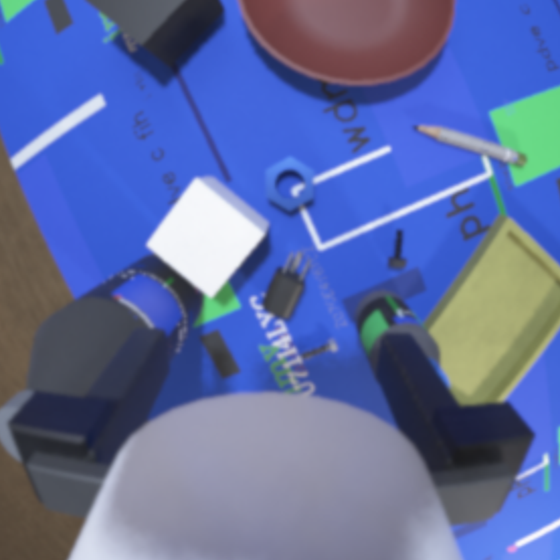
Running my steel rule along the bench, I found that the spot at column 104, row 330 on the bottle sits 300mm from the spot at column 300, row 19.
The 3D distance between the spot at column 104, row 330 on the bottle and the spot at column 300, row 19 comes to 300mm.
